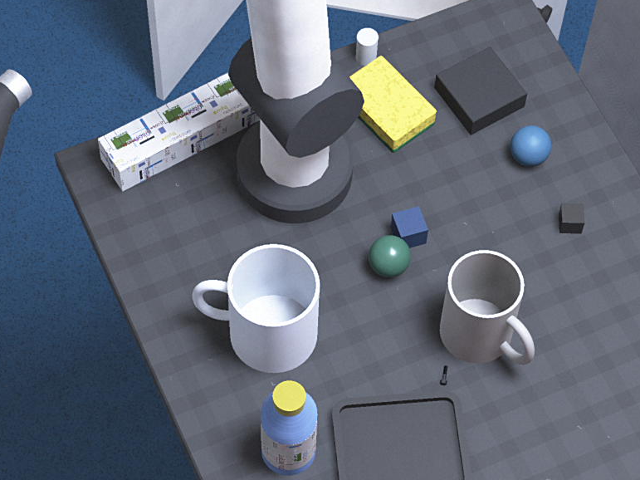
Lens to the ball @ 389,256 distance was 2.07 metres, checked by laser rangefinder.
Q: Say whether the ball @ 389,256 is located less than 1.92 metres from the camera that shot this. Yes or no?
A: no
